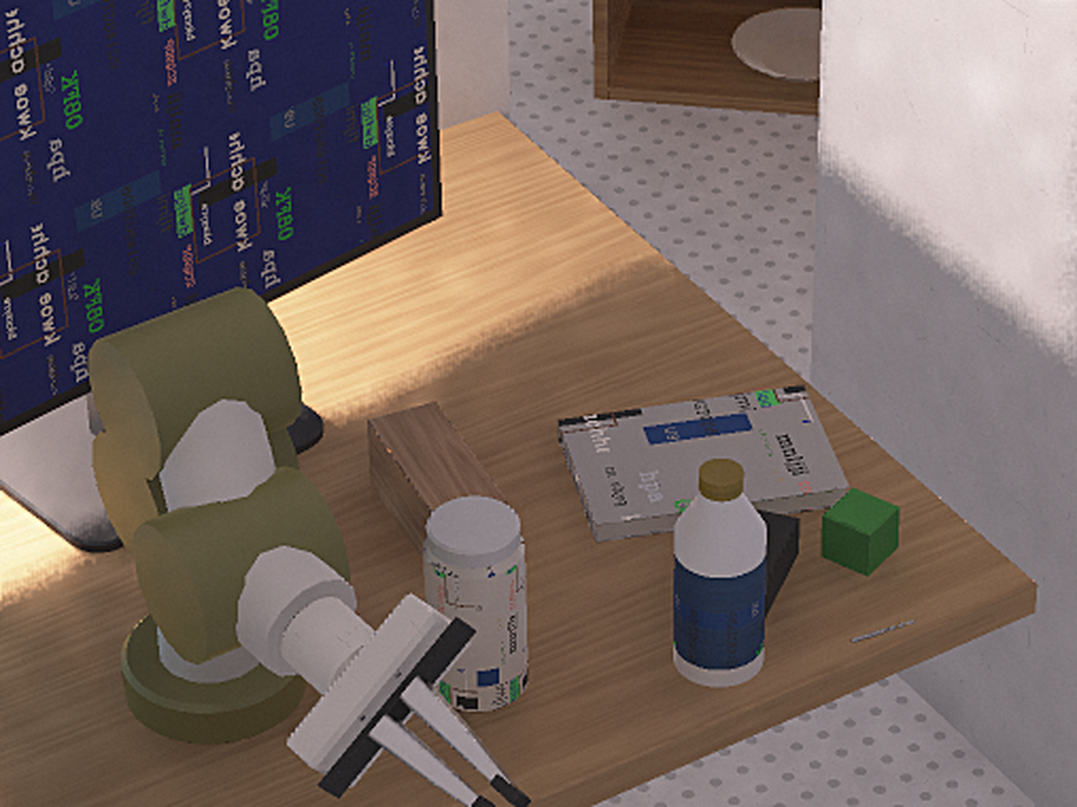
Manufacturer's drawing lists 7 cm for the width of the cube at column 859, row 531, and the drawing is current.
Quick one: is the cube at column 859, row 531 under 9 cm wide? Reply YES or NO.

YES

